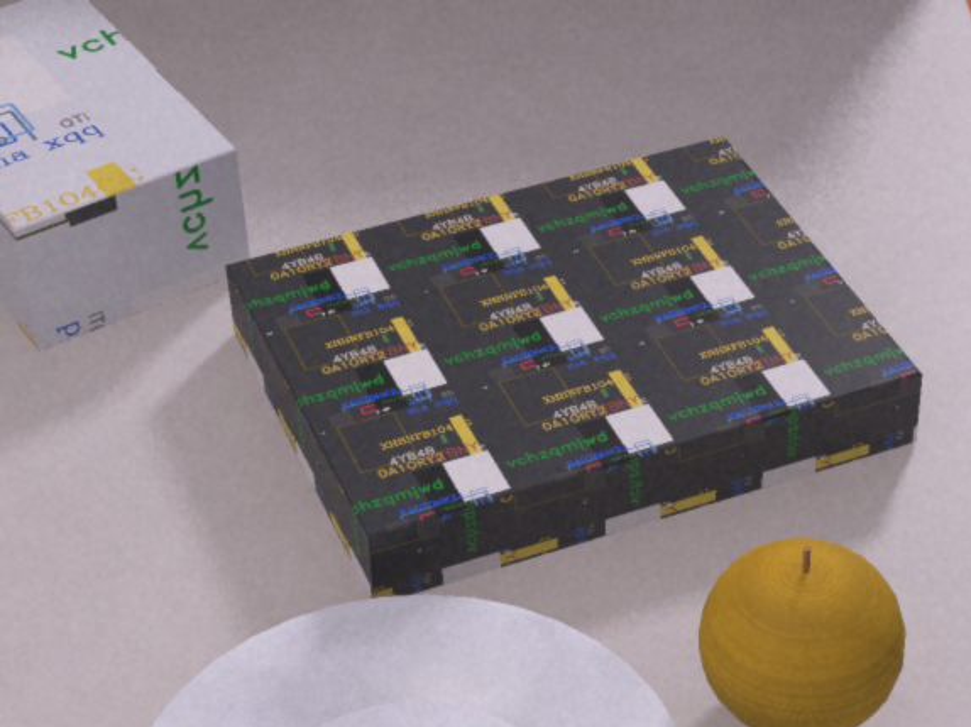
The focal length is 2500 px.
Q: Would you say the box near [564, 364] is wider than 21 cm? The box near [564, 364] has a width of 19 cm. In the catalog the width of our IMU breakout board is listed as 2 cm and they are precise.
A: No
